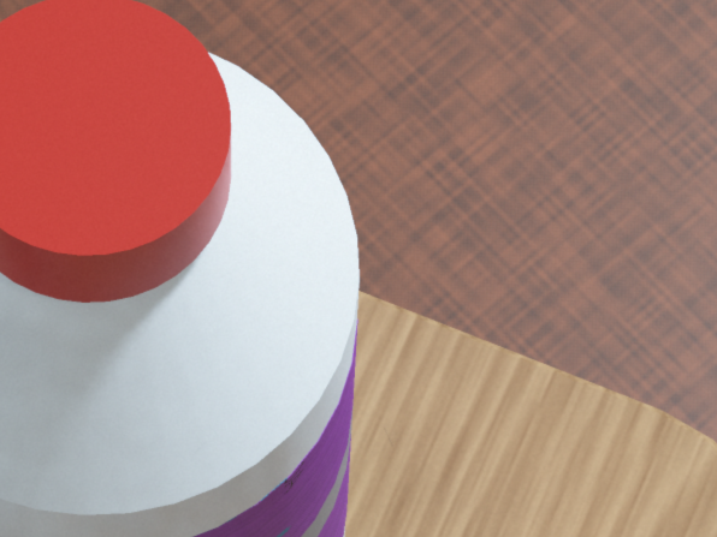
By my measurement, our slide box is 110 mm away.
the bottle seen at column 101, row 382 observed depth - 620 mm
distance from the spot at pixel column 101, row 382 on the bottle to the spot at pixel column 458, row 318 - 283 mm
